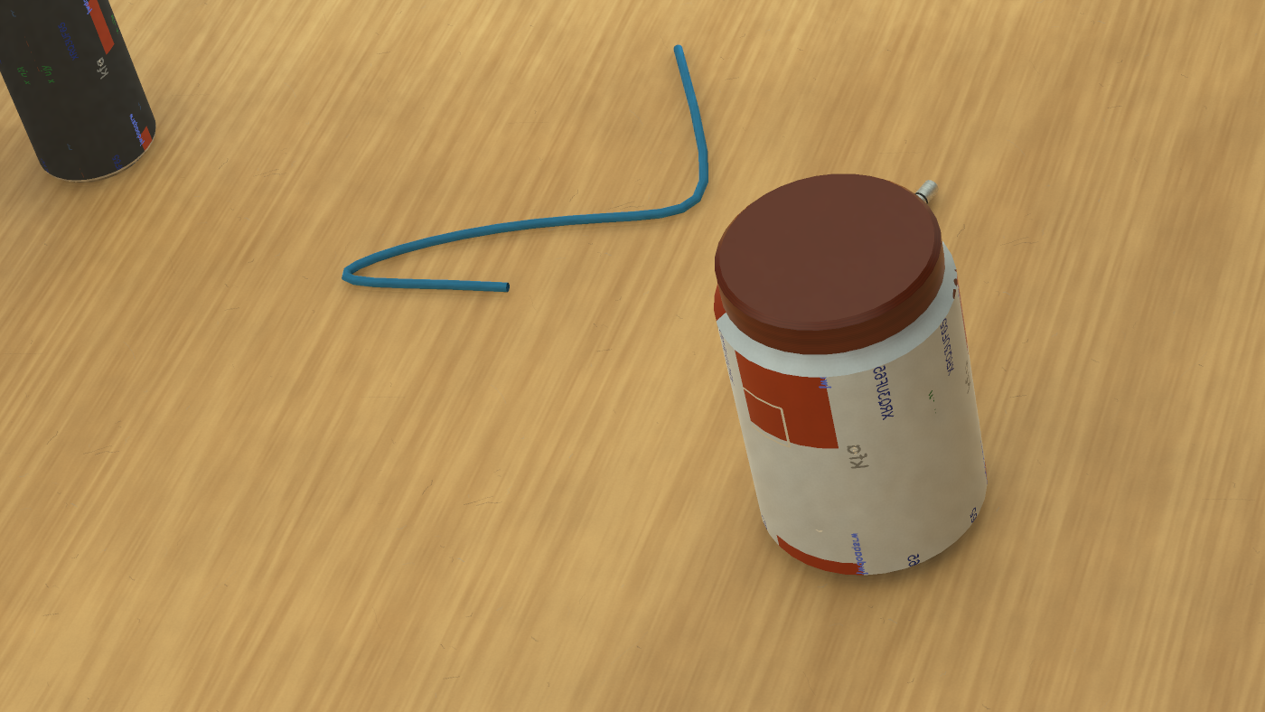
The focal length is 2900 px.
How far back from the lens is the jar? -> 93.3cm
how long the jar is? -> 13.9cm
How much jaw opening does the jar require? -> 7.9cm
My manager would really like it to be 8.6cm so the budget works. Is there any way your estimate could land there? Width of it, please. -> 7.9cm
